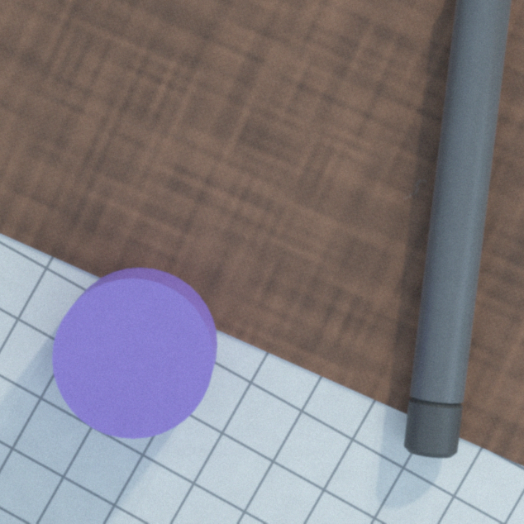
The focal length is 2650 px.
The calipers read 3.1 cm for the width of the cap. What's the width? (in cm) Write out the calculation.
Physical size ≈ 3.1 cm (your figure)
So the width is 3.1 cm.
